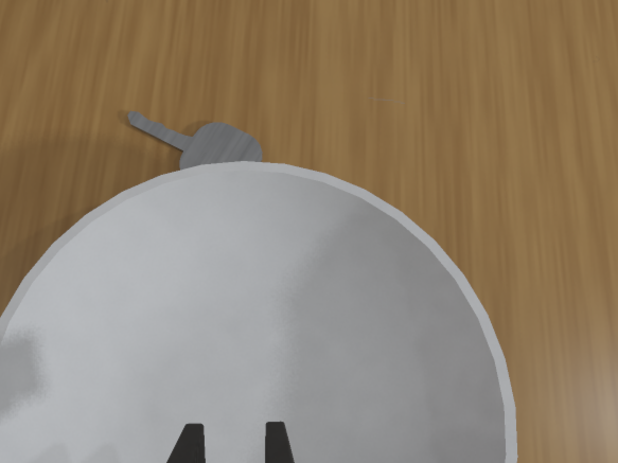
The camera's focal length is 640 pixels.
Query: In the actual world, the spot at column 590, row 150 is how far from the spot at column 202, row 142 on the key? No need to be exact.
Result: That's roughly 14 centimetres.
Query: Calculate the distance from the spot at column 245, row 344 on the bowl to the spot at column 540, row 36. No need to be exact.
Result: Roughly 17 centimetres in a straight line.
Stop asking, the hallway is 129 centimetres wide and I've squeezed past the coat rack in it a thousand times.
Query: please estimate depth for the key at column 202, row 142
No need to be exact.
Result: That's 23 centimetres.
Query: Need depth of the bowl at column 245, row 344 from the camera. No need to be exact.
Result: 21 centimetres or so.
